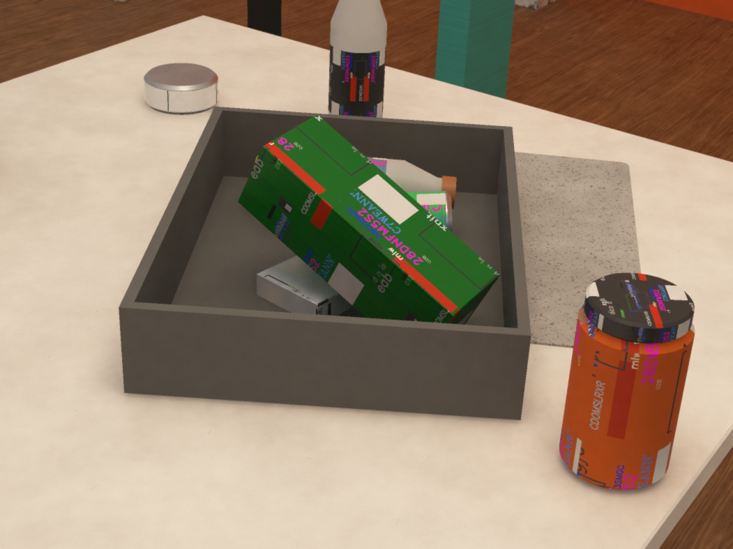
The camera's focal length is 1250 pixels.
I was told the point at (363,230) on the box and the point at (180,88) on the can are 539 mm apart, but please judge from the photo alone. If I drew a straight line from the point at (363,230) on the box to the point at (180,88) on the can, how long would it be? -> A string stretched from the point at (363,230) on the box to the point at (180,88) on the can would measure 533 mm.
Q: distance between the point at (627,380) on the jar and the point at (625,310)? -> The direct distance between the point at (627,380) on the jar and the point at (625,310) works out to 46 mm.
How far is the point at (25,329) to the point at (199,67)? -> In the real scene, the point at (25,329) and the point at (199,67) are separated by 542 mm, point to point.
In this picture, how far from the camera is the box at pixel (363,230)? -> The distance from the camera to the box at pixel (363,230) is 964 mm.
